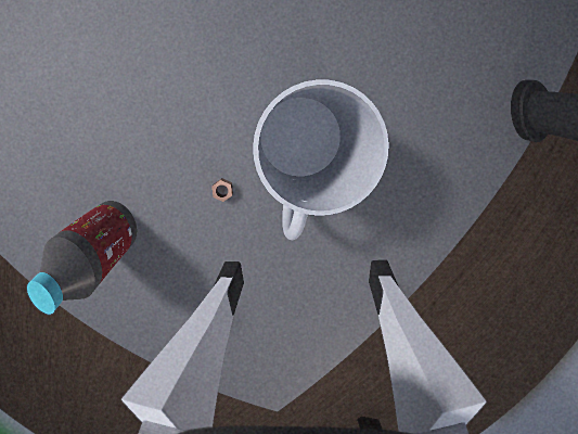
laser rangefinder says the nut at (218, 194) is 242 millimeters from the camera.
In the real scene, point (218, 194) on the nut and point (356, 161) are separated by 124 millimeters, point to point.
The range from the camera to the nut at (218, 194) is 242 millimeters.
